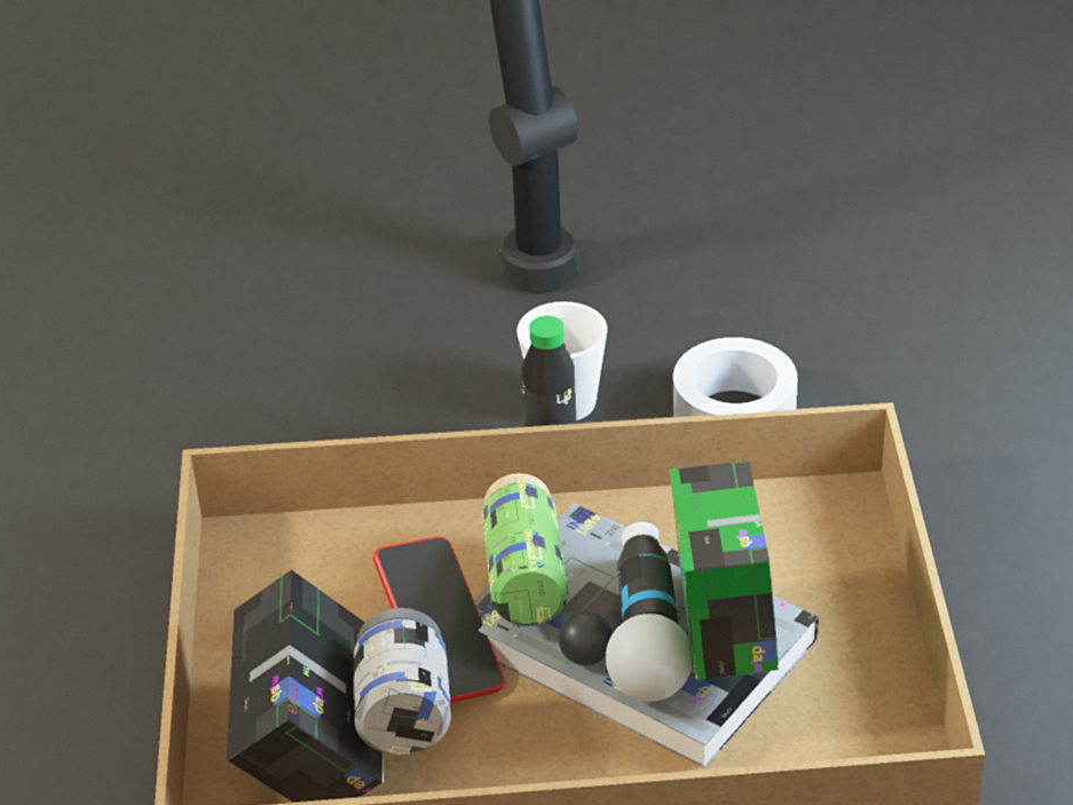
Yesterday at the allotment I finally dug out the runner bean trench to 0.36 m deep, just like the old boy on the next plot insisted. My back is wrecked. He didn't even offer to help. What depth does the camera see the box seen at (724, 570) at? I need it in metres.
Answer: Roughly 1.8 metres
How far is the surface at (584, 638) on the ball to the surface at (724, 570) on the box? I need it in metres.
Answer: Roughly 0.14 metres
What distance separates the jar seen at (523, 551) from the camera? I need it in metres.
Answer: Roughly 1.89 metres
